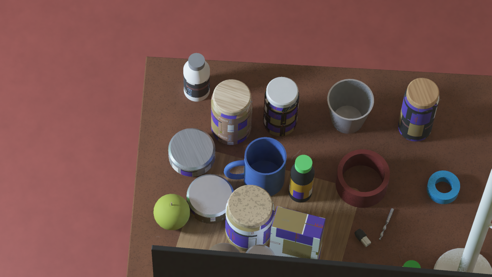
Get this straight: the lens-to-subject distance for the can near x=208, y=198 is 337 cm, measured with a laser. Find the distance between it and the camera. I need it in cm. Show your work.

Distance from the camera ≈ 337.0 cm (your figure)
Answer: 337.0 cm
